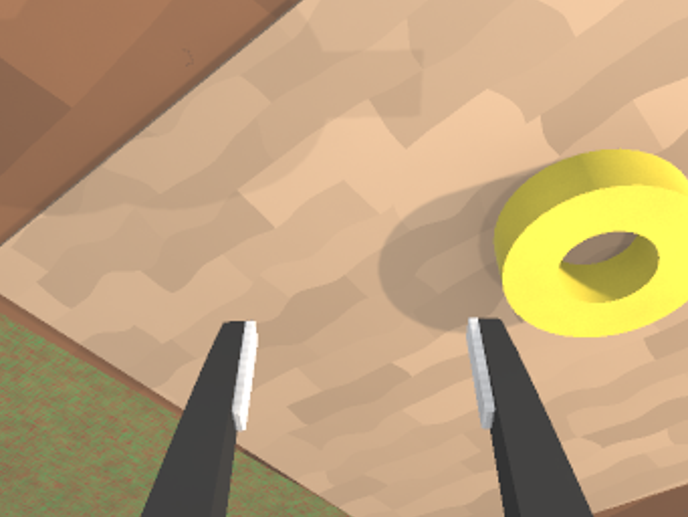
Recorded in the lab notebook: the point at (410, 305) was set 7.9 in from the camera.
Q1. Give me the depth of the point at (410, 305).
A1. 7.9 in

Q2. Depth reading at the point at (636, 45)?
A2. 5.7 in

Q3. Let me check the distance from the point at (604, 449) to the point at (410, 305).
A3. 4.1 in

